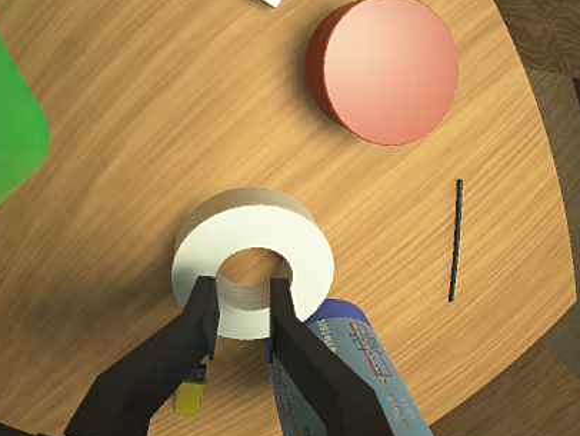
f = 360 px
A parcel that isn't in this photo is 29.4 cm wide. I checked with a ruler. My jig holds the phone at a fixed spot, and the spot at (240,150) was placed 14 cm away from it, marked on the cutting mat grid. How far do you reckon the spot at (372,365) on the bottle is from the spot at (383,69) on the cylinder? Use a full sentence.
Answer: Measured in 3D, the distance from the spot at (372,365) on the bottle to the spot at (383,69) on the cylinder is 11.8 cm.
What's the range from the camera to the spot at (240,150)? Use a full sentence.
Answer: In camera coordinates, the spot at (240,150) has a depth of 14 cm.
